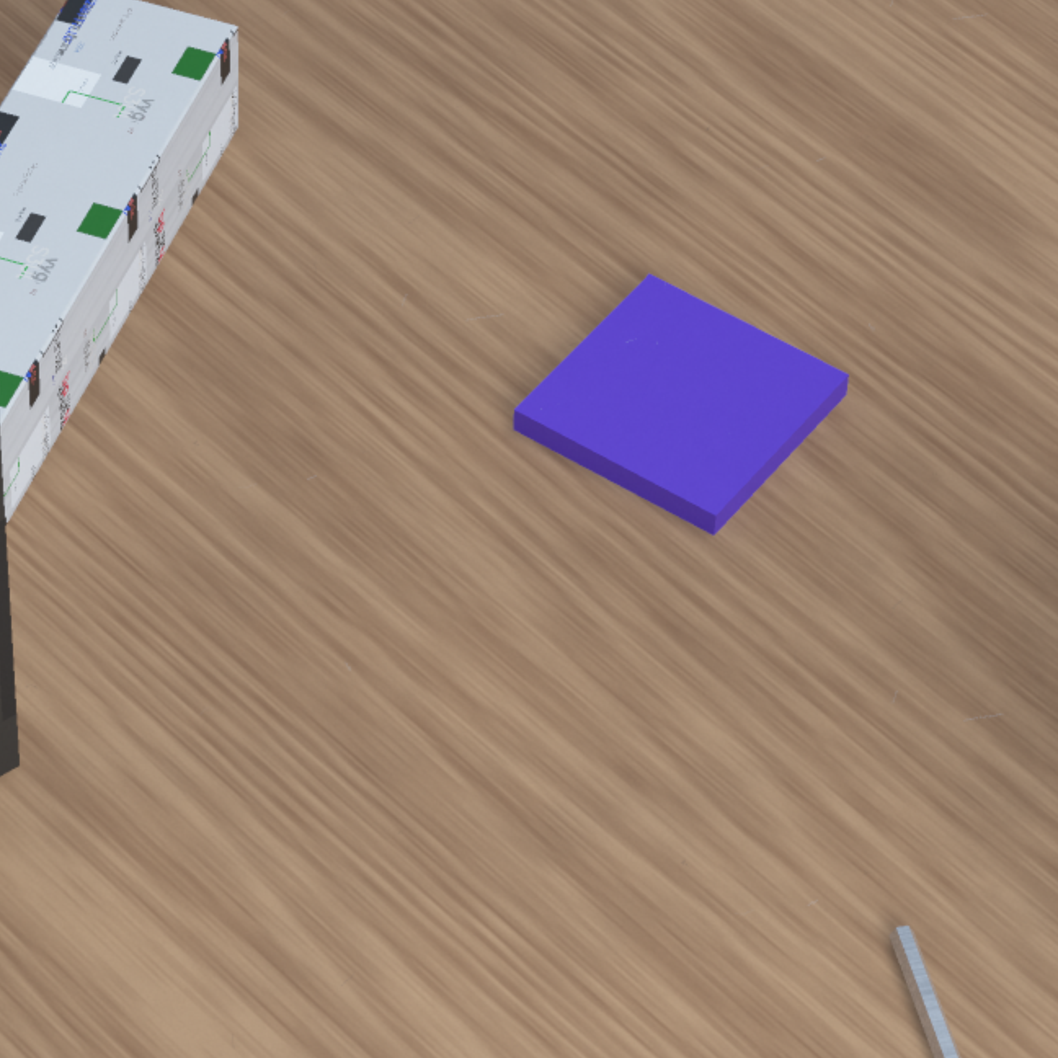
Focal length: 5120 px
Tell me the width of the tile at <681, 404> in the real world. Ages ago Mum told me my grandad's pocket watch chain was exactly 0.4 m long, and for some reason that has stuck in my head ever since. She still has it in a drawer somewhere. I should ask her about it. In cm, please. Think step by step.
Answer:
Distance ≈ 128.0 cm
Opposite edges: (577, 347), (786, 458)
Span in the image = √((786 − 577)² + (458 − 347)²) = 237 px
Physical span = distance × span in the image ÷ focal length = 128.0 × 237 ÷ 5120 = 5.9 cm
